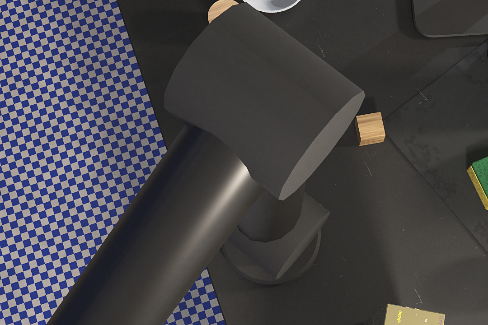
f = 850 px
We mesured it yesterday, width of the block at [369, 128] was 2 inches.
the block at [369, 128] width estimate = 2 inches
